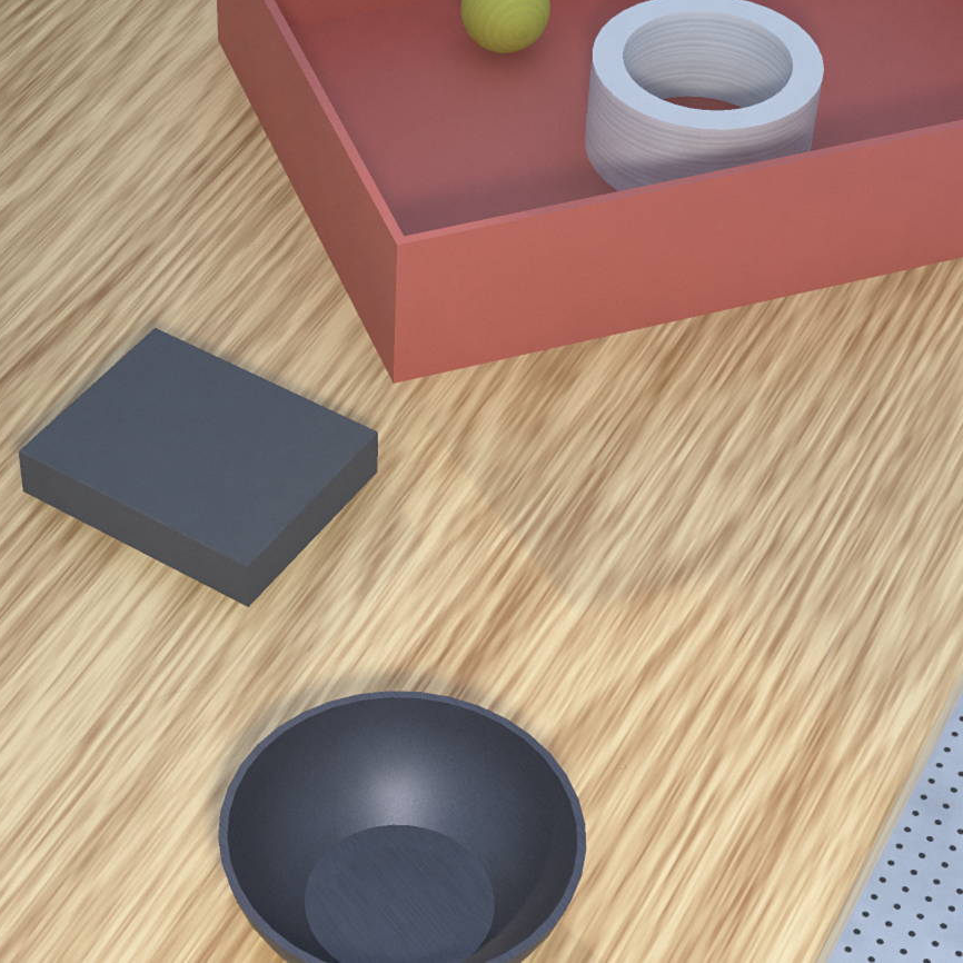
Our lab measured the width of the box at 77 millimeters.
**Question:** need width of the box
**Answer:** 77 millimeters

